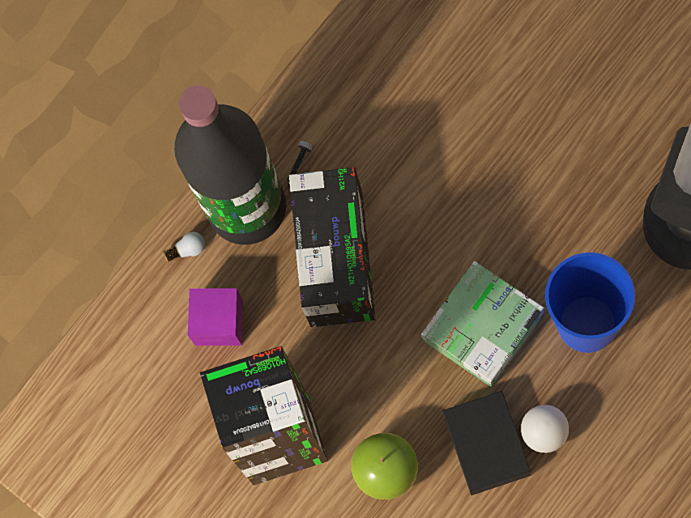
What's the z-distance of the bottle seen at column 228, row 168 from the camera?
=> about 184 cm
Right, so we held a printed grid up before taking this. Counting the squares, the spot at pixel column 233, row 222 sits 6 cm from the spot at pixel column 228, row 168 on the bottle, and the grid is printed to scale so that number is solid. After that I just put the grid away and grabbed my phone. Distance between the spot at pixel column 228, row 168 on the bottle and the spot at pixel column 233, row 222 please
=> 6 cm
